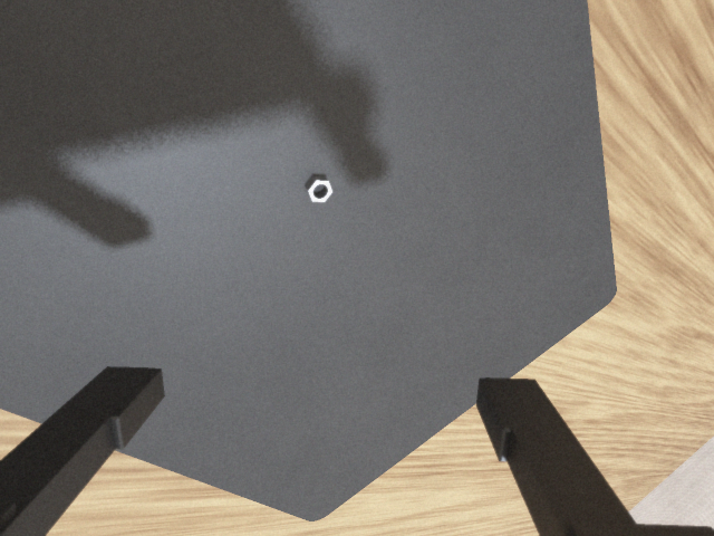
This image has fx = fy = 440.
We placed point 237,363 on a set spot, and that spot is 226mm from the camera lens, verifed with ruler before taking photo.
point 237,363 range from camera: 226mm
